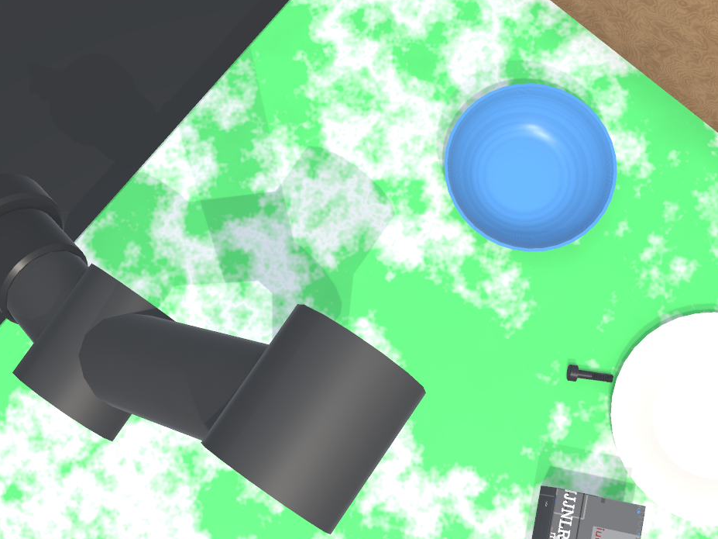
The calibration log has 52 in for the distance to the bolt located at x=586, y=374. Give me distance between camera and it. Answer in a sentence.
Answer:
The camera is 52 in from the bolt located at x=586, y=374.
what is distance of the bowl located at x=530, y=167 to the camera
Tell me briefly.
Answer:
53.6 in from the camera.
